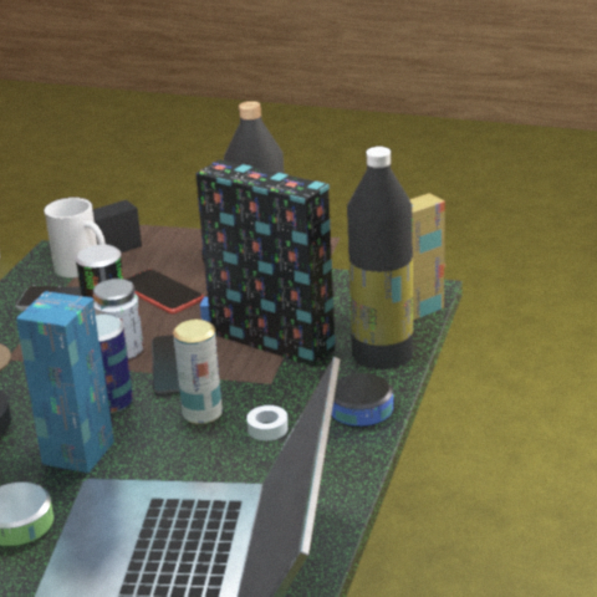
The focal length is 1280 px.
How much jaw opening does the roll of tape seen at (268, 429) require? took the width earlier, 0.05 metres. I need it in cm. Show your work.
True size = 5.0 cm, as given
There's nothing to calculate: the width is 5.0 cm.
